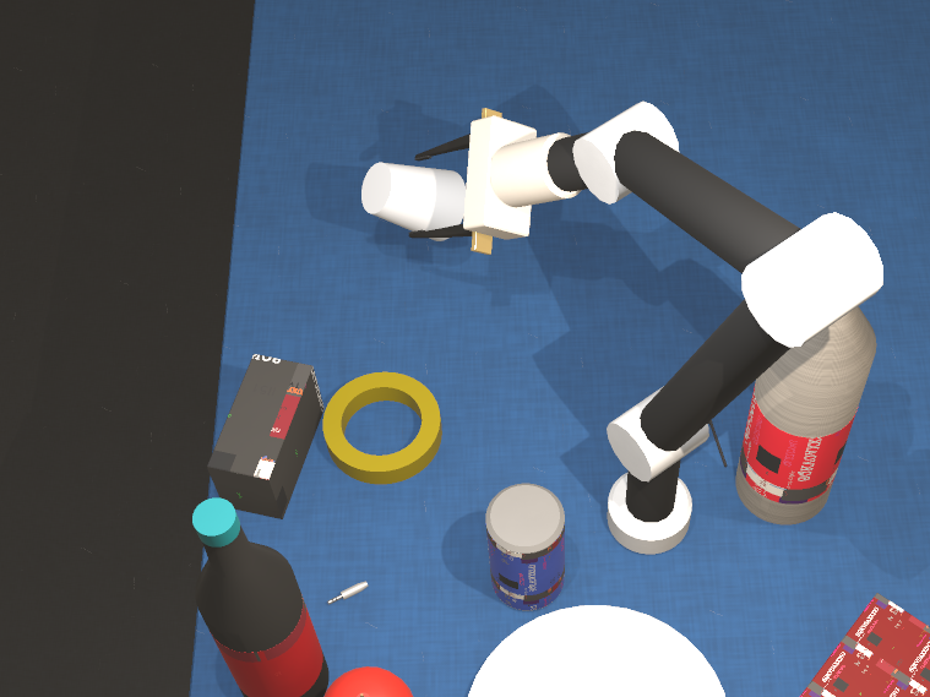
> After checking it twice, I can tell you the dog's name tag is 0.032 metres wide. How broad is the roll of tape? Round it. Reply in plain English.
It measures about 0.1 metres.
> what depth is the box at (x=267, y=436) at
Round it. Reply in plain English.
I'd say 1.3 metres.
